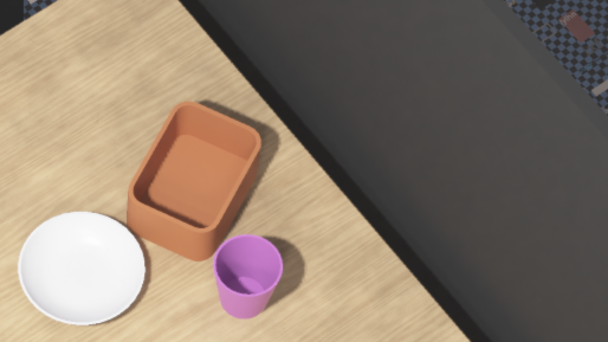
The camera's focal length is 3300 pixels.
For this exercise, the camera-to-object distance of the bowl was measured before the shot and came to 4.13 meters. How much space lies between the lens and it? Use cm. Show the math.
Distance ~ 413.0 cm (given)
Answer: 413.0 cm
